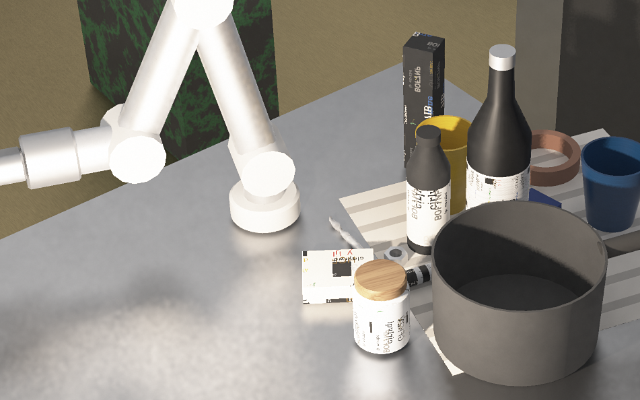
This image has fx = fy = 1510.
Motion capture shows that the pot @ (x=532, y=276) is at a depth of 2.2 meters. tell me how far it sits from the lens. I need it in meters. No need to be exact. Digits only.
2.2
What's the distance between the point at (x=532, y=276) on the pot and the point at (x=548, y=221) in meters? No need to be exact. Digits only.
0.1
